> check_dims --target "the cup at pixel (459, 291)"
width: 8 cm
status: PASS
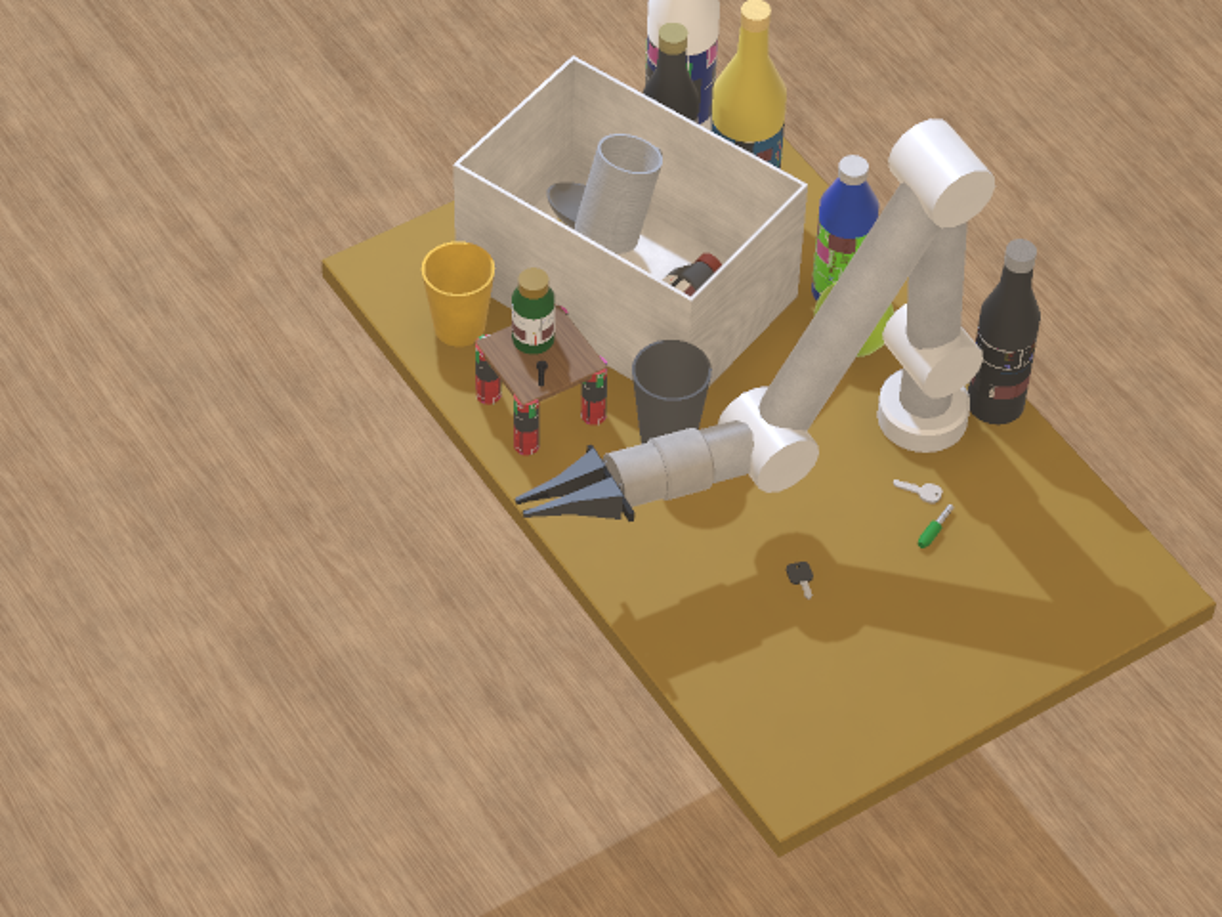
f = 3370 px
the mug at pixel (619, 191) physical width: 8 cm.
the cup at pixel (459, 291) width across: 8 cm.
